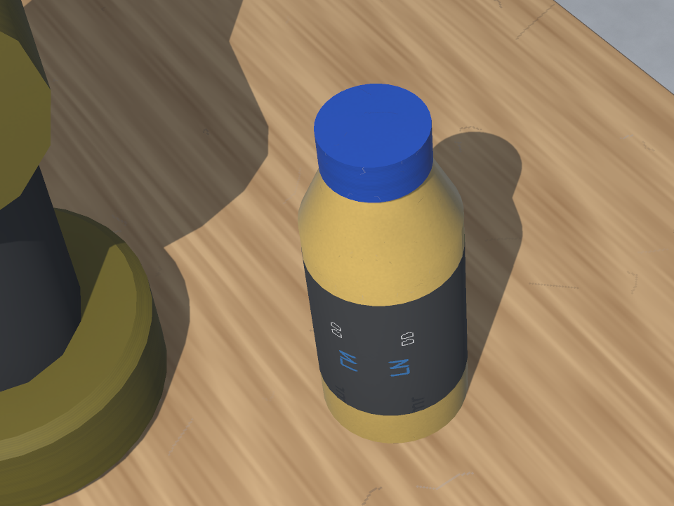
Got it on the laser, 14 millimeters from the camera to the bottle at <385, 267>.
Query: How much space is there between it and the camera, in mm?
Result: I think there's been a mix-up: it looks like 389 millimeters, not 14 millimeters.
